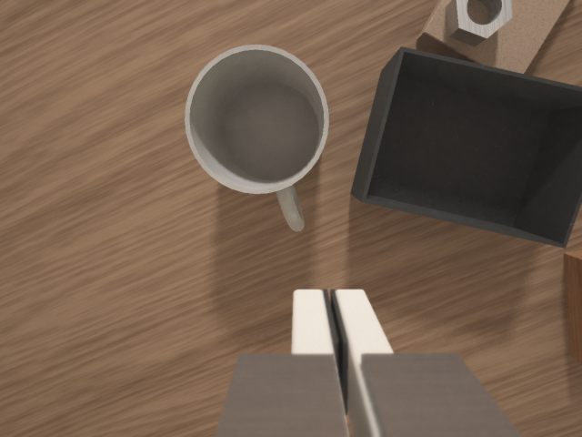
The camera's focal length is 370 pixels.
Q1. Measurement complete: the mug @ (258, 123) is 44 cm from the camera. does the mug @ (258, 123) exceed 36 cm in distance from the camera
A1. Yes.

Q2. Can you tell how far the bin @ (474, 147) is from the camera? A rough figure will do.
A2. 43 cm.

